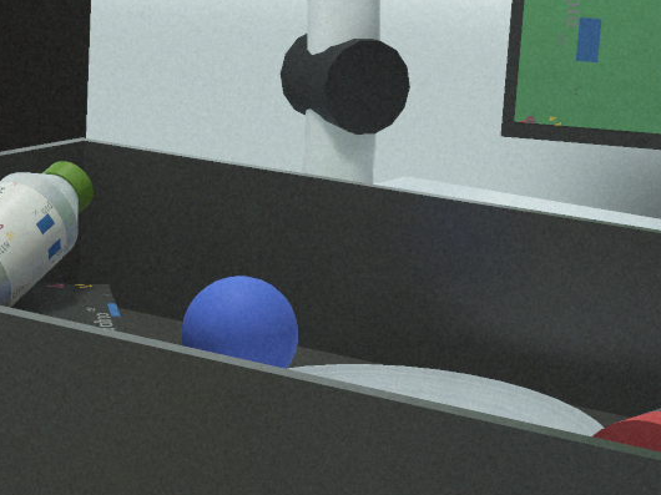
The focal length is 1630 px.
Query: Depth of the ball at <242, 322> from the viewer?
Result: 90.9 centimetres
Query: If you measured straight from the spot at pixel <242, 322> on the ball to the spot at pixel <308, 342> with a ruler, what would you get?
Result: 19.9 centimetres
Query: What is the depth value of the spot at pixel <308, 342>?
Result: 110.3 centimetres
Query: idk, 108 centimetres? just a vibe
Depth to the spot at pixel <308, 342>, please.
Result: 110.3 centimetres
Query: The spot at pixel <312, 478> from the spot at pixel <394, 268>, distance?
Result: 42.1 centimetres
